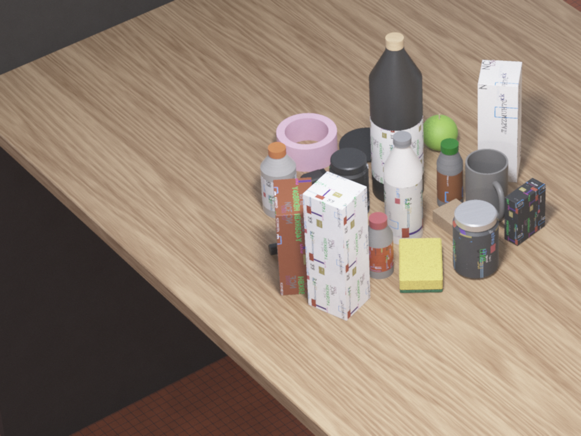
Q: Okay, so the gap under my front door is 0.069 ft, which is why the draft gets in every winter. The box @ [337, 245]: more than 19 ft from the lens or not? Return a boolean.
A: false
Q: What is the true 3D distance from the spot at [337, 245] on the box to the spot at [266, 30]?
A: That's roughly 3 ft.
